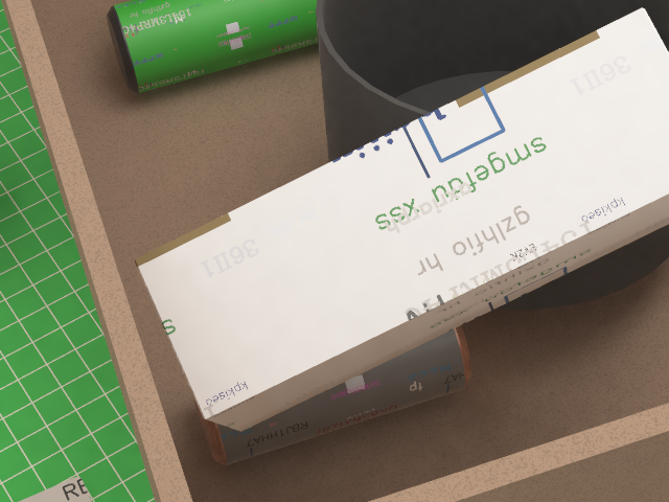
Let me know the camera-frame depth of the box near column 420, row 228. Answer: Around 25 in.
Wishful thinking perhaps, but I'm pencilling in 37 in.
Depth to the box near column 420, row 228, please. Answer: The camera is 25 in from the box near column 420, row 228.
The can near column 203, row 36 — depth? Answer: I'd estimate 37 in.
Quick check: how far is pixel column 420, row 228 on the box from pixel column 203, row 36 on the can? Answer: ~13 in
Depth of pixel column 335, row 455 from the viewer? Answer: It's about 32 in away.
